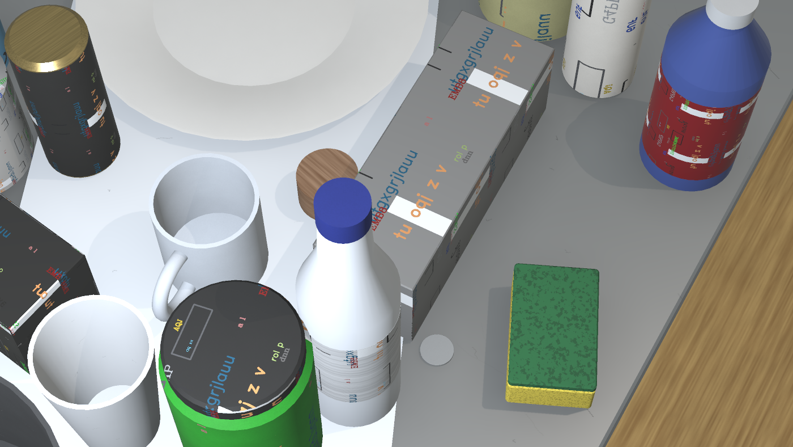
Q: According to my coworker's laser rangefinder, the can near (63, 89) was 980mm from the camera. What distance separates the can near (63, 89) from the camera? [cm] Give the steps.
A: Depth ~ 98.0 cm (given)
So the depth is 98.0 cm.
